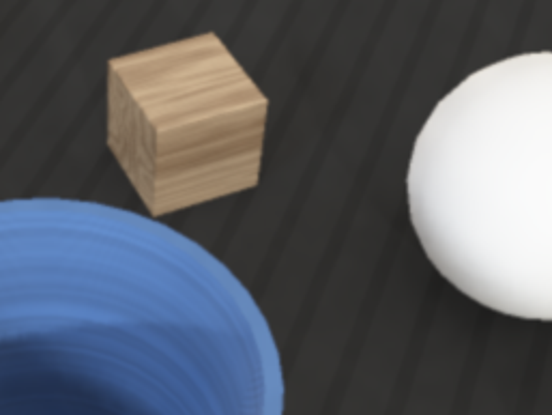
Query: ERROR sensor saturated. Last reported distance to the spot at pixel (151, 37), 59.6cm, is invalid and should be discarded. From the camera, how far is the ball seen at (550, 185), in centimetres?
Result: The distance from the camera to the ball seen at (550, 185) is 29.1cm.
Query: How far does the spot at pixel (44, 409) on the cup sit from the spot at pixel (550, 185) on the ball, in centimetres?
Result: A string stretched from the spot at pixel (550, 185) on the ball to the spot at pixel (44, 409) on the cup would measure 12.5cm.
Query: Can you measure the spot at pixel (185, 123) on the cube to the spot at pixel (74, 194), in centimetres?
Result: The direct distance between the spot at pixel (185, 123) on the cube and the spot at pixel (74, 194) works out to 4.5cm.
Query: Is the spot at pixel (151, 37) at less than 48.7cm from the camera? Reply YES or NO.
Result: YES.
